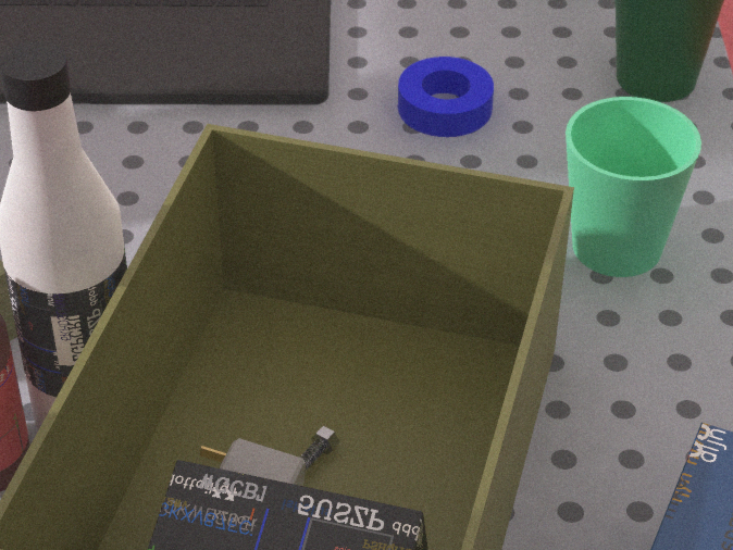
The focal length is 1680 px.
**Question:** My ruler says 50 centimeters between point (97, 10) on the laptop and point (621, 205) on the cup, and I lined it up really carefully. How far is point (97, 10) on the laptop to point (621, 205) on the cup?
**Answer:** 50 centimeters

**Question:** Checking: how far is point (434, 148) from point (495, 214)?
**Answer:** 23.7 centimeters

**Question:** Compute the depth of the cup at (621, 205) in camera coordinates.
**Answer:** 111.4 centimeters

